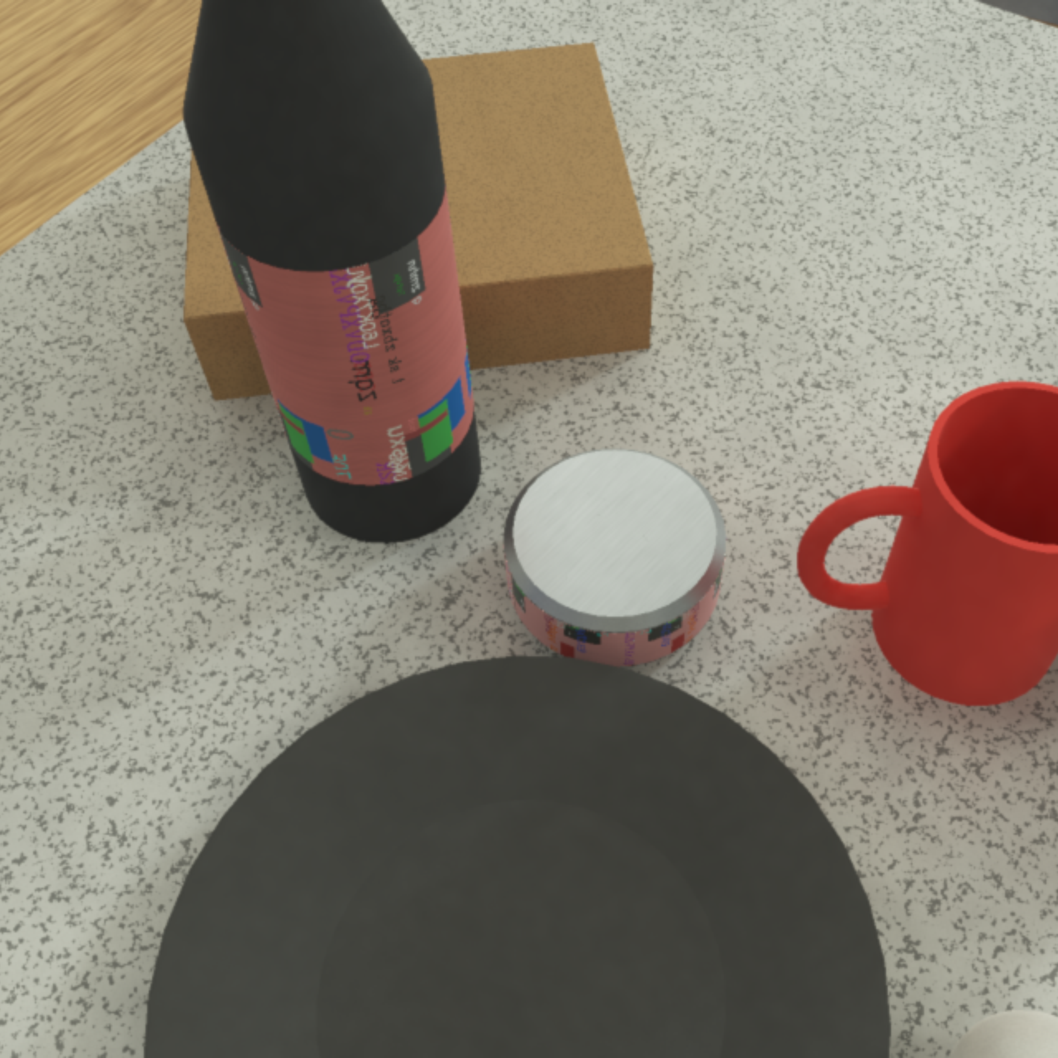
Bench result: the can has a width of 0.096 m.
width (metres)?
0.096 m.
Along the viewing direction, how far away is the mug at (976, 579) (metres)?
0.466 m.
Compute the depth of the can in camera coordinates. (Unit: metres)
0.534 m.
